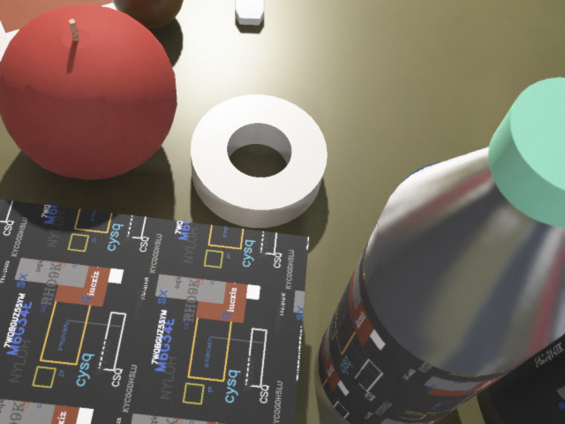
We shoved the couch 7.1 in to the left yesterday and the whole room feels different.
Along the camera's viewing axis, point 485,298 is 6.6 in out.
